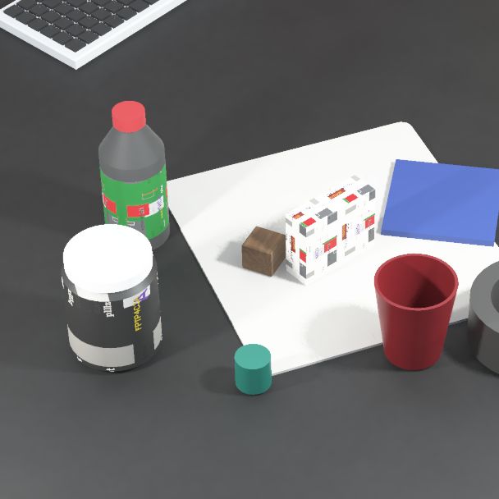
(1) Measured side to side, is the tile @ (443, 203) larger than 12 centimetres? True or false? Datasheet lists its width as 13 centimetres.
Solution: true
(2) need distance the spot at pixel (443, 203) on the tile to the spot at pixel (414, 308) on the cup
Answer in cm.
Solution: It comes to 30 centimetres.
